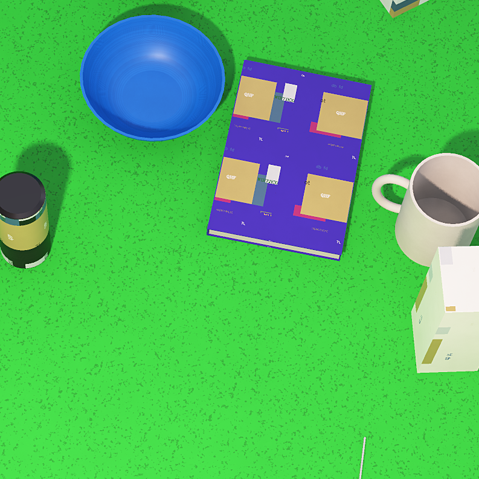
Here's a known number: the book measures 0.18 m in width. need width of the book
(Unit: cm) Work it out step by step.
Physical size ≈ 18.0 cm (your figure)
No estimate is needed, so the answer is 18.0 cm.
